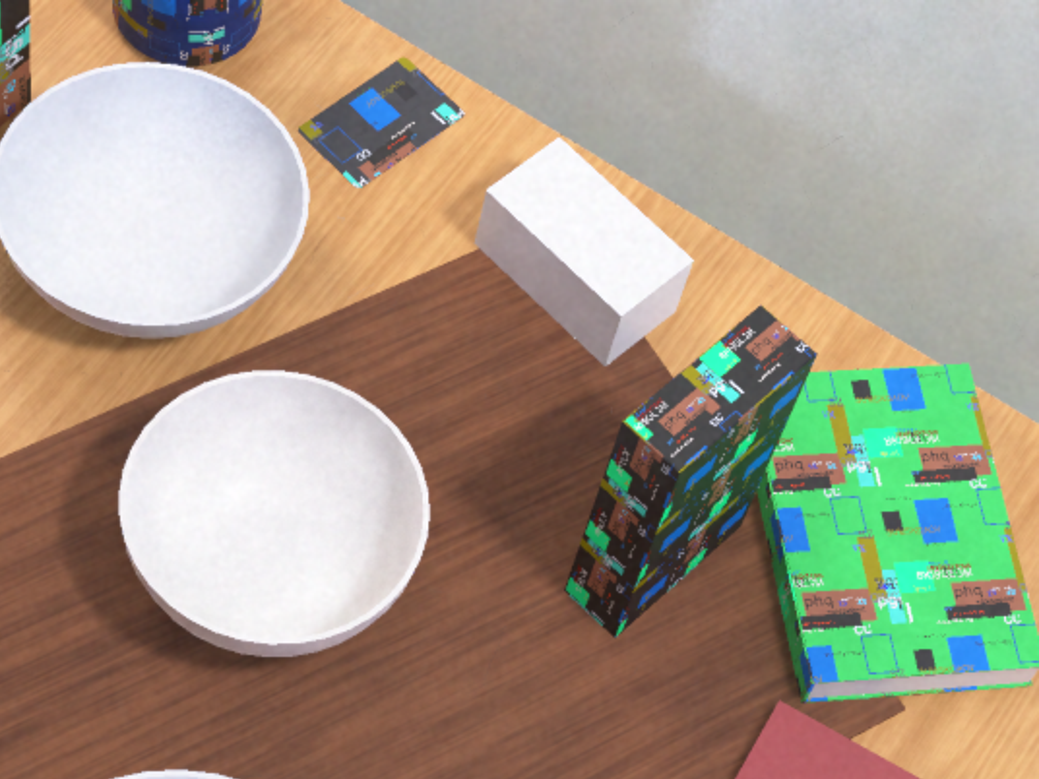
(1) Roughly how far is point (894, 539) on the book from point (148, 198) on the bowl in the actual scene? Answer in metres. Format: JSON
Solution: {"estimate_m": 0.46}
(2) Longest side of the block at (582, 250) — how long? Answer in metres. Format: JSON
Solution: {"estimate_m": 0.12}
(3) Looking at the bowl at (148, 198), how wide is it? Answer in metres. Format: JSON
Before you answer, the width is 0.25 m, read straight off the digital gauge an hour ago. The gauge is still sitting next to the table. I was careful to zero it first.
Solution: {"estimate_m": 0.25}
